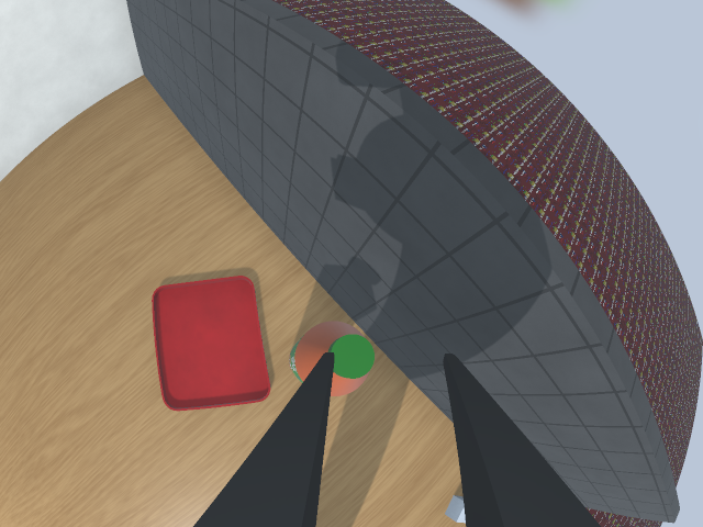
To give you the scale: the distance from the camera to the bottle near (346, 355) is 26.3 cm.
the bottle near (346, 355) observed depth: 26.3 cm
